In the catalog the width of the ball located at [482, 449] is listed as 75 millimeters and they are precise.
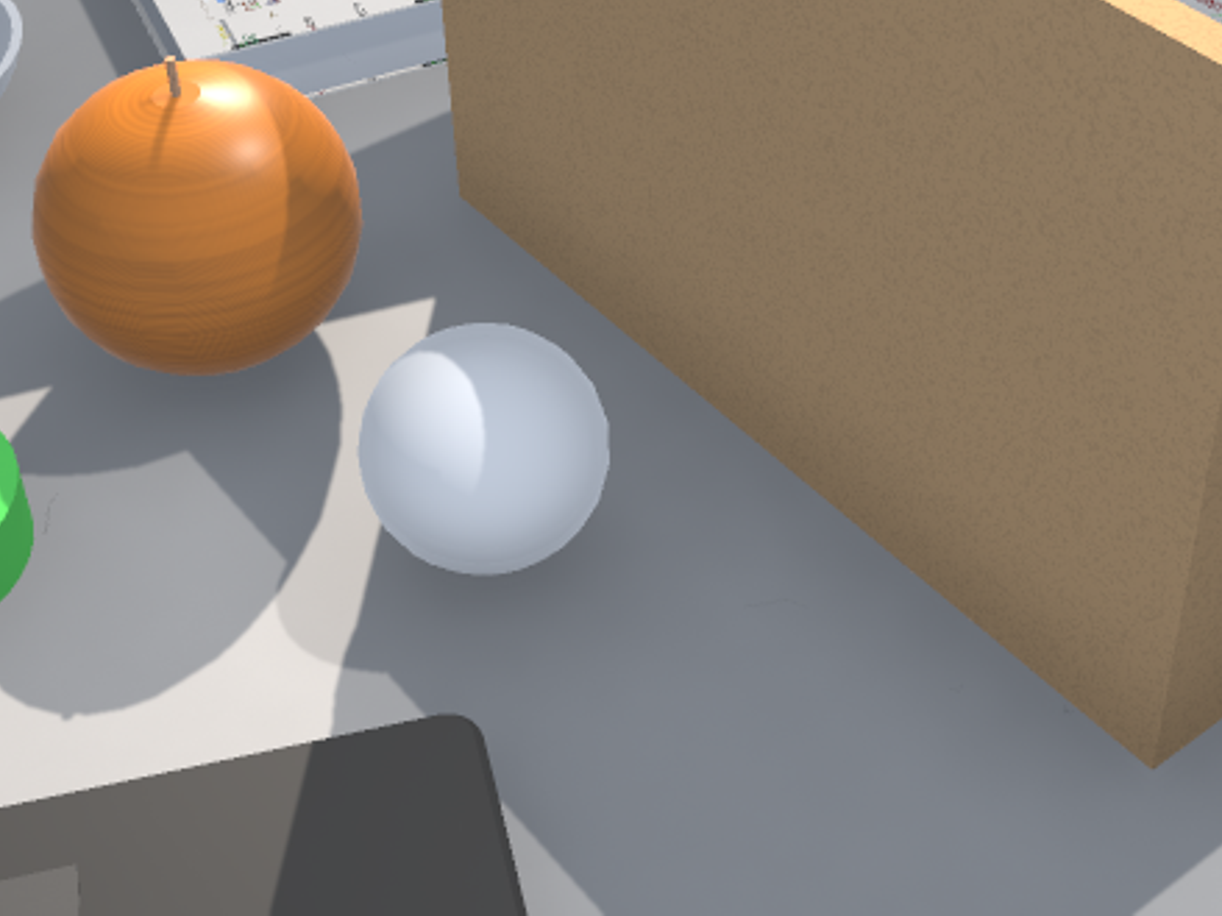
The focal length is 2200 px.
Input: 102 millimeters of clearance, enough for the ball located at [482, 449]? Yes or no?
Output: Yes.
